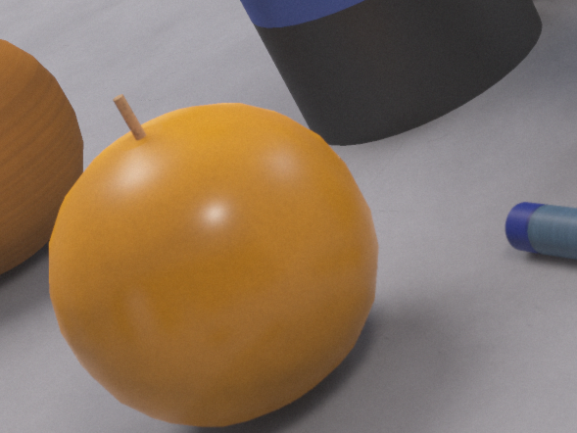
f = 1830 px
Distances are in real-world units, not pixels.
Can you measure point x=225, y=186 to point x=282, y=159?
About 1.5 centimeters.

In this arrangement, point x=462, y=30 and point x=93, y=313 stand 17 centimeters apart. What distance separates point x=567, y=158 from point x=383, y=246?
About 5.1 centimeters.

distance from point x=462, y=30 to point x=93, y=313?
17 centimeters.

